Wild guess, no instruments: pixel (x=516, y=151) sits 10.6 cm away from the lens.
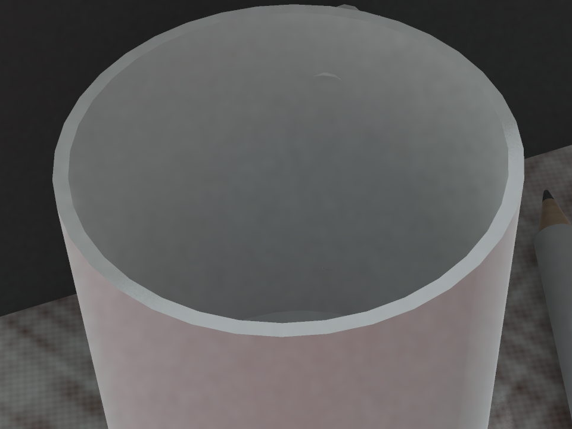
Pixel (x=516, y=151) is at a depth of 25.2 cm.
